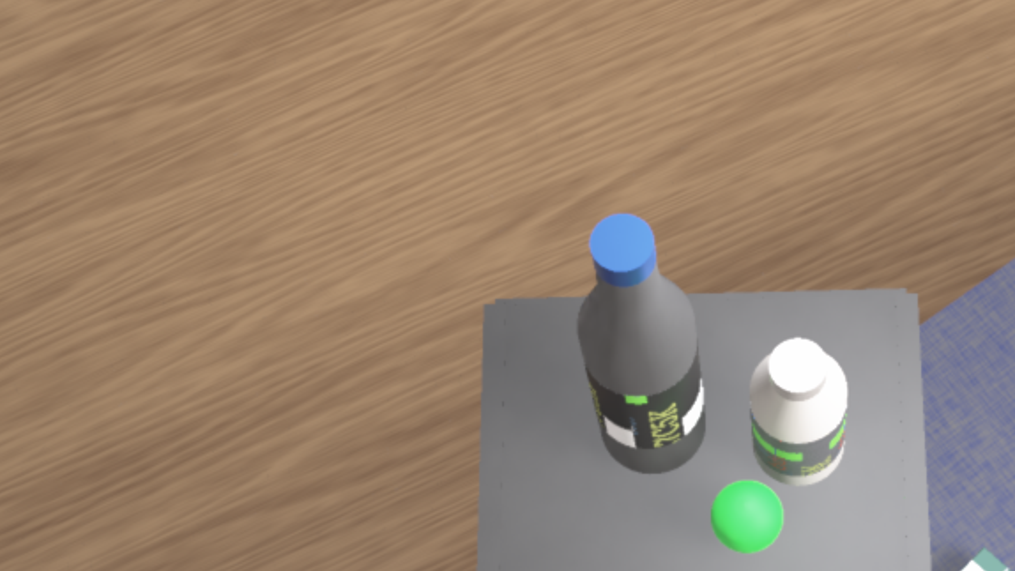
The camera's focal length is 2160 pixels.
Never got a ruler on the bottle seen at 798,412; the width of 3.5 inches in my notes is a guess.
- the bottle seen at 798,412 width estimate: 1.9 inches
